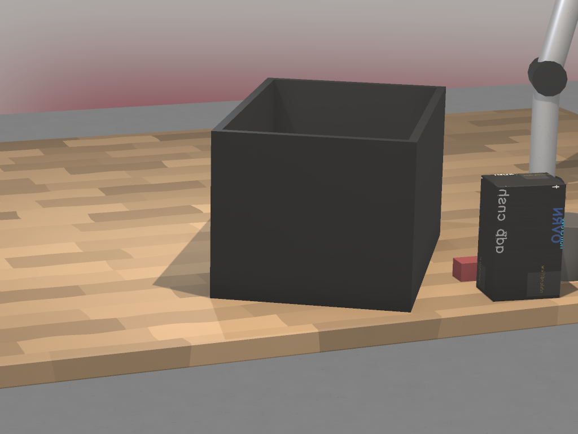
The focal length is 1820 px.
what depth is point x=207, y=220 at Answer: It's roughly 2.72 m from the lens.
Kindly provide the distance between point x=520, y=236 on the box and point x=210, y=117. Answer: It's about 4.57 m.
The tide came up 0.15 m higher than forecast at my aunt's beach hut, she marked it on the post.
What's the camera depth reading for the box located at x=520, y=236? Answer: That's 2.33 m.
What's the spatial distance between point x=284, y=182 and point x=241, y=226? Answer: Approximately 0.08 m.
